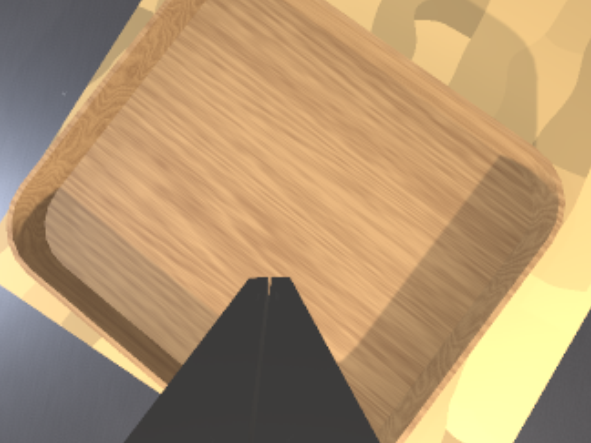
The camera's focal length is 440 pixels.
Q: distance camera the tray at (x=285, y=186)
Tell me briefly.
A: The tray at (x=285, y=186) has a depth from the camera of 224 mm.
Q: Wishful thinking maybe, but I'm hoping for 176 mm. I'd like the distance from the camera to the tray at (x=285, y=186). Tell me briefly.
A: Measured from the camera, the tray at (x=285, y=186) is 224 mm away.
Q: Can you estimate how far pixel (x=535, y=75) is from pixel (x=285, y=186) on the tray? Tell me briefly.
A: The Euclidean distance from pixel (x=285, y=186) on the tray to pixel (x=535, y=75) measures 139 mm.
